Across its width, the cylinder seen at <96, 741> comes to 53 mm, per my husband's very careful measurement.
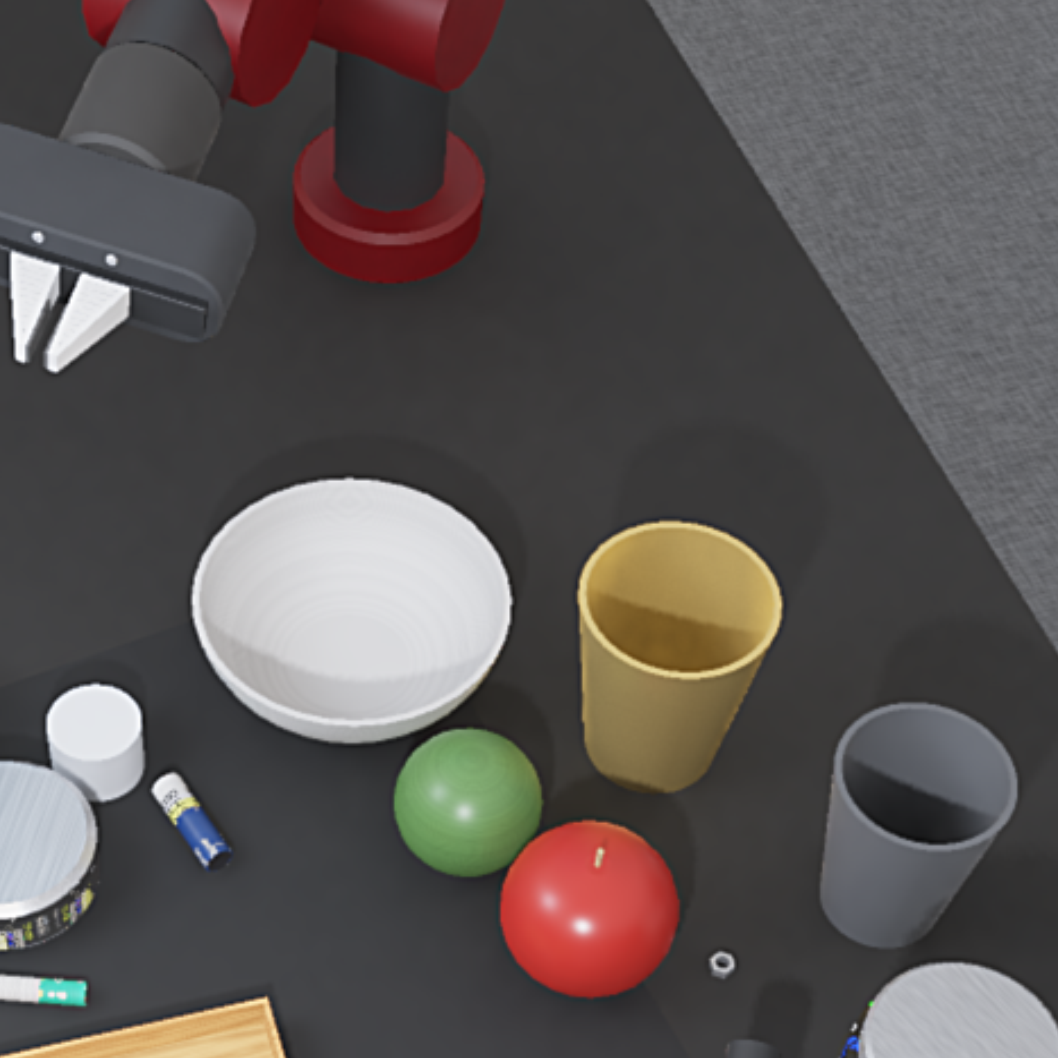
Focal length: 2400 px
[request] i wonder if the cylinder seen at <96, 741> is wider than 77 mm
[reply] No.
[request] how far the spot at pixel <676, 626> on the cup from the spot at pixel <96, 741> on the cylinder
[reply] 354 mm
